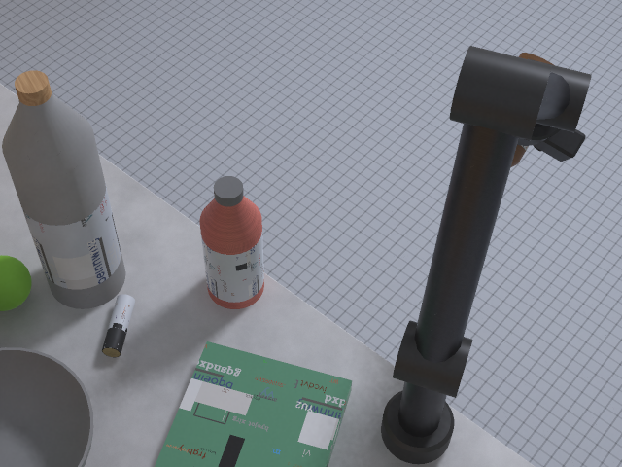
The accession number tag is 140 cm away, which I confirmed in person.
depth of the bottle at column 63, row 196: 95 cm
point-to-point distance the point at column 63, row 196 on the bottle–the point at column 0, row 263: 17 cm
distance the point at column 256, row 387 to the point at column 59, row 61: 180 cm
